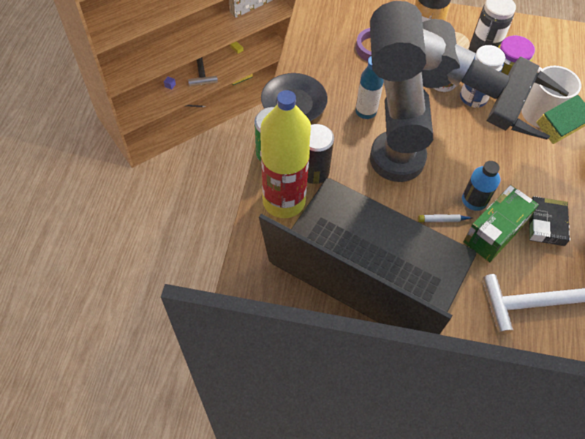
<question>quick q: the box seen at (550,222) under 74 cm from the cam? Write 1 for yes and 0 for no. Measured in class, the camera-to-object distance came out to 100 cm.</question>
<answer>0.</answer>
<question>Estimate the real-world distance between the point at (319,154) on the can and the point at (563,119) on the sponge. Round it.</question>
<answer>37 cm.</answer>
